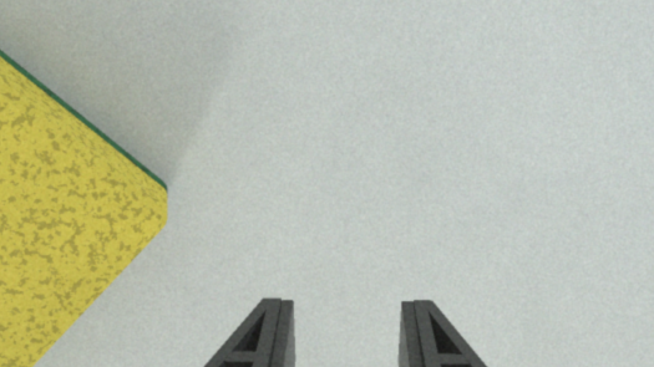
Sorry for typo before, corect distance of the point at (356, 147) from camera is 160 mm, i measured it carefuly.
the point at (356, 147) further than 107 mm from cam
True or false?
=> True.
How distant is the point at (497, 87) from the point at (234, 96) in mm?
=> 71 mm.
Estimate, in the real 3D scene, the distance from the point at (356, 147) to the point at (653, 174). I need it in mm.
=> 97 mm.
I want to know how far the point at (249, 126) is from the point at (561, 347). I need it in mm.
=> 125 mm.
